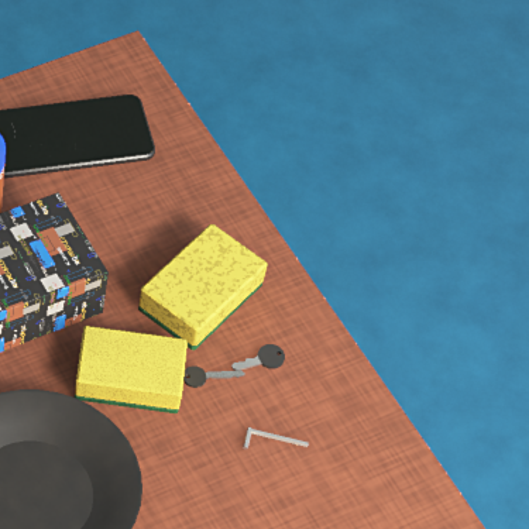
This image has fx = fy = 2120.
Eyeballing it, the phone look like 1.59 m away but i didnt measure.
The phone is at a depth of 1.94 m.
